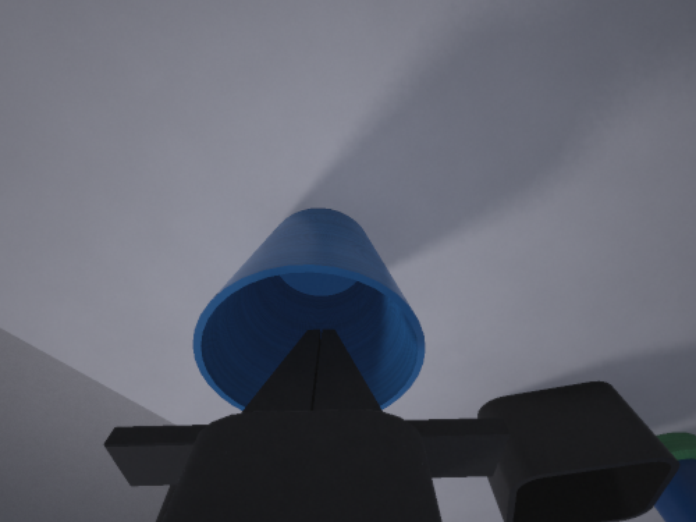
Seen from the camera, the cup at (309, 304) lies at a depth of 20 cm.
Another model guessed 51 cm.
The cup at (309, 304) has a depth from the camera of 20 cm.
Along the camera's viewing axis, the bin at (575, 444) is 24 cm out.
